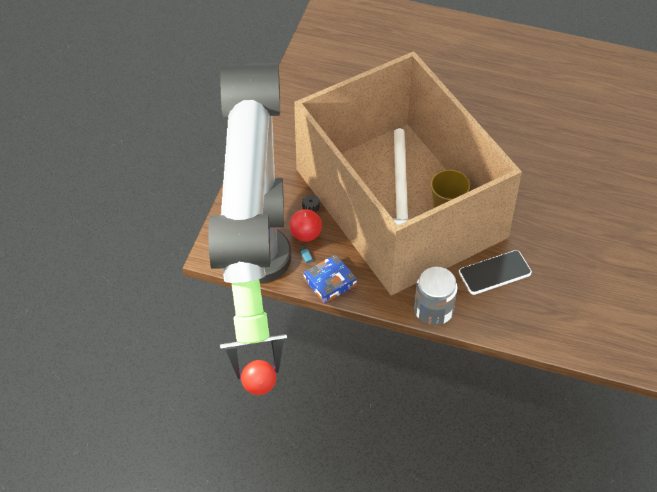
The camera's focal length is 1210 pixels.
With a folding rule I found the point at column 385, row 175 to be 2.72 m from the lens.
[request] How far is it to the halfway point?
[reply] That comes to 1.36 m.
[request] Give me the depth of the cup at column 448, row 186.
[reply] 2.65 m from the camera.
